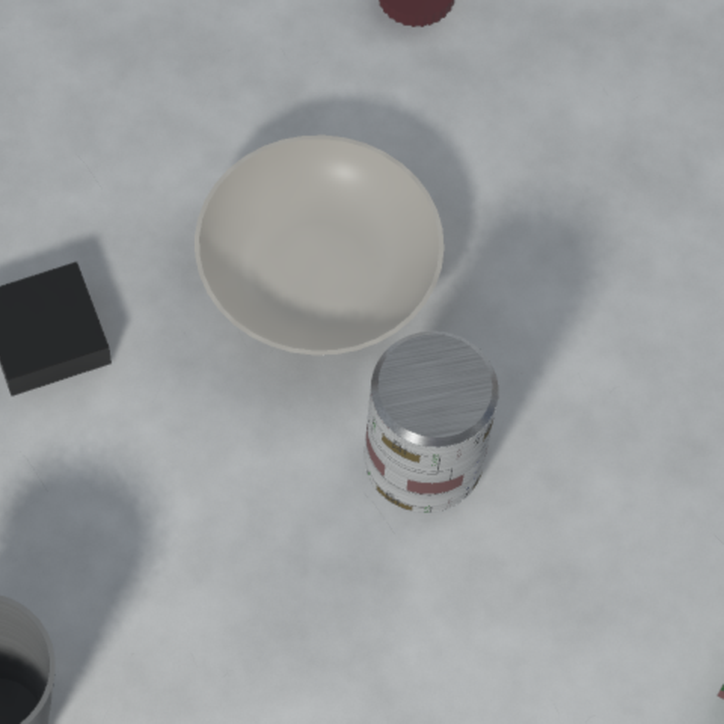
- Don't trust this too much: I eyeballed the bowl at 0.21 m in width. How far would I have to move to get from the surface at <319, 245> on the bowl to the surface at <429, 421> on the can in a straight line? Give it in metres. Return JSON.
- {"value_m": 0.21}
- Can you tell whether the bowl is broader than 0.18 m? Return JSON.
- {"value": false}
